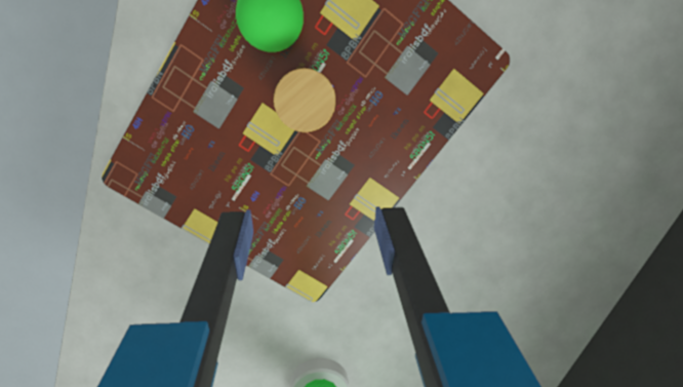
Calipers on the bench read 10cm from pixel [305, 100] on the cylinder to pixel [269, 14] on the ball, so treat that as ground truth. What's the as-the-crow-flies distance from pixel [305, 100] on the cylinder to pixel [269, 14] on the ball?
10cm.
